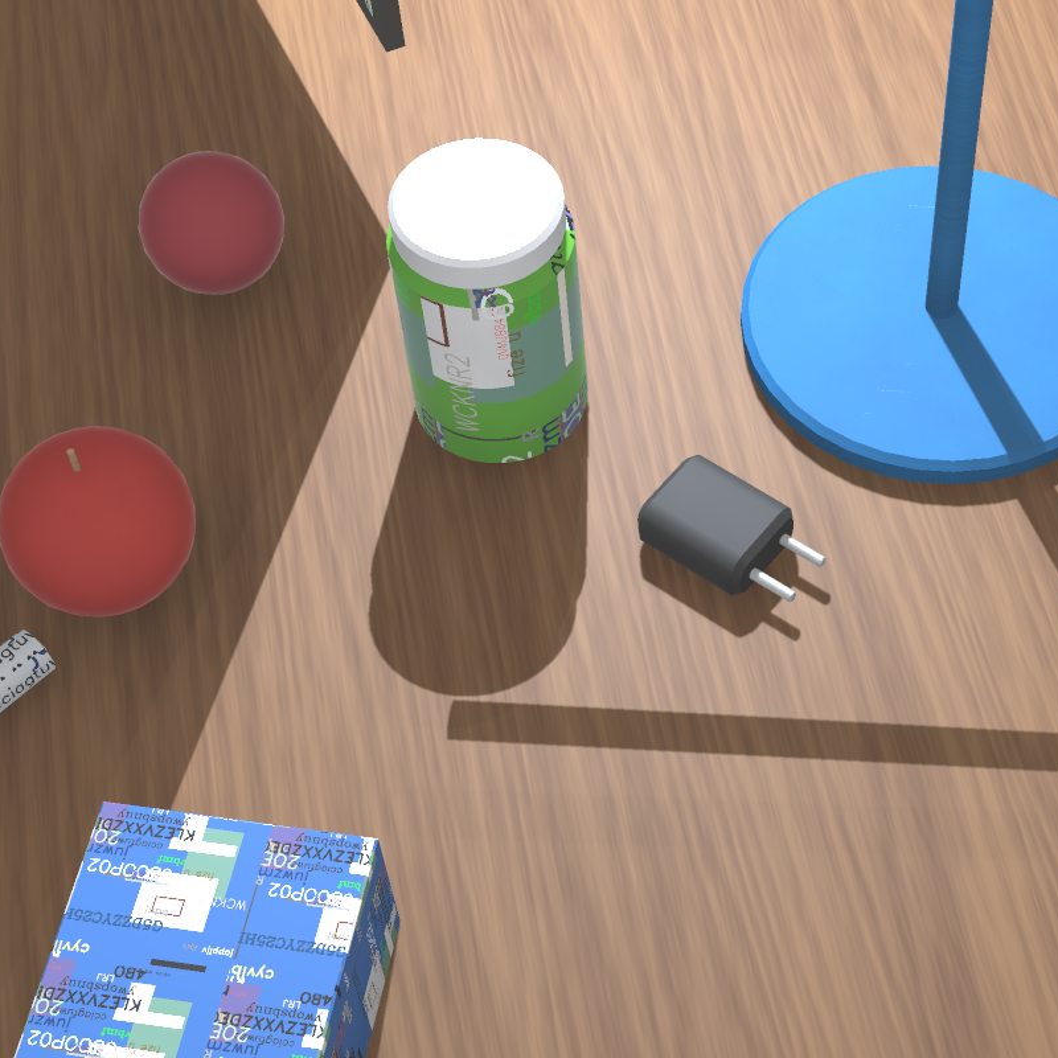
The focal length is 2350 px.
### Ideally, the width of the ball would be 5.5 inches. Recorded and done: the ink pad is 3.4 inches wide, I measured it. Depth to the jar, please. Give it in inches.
32.4 inches from the camera.

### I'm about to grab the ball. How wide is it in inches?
The ball: about 2.2 inches.

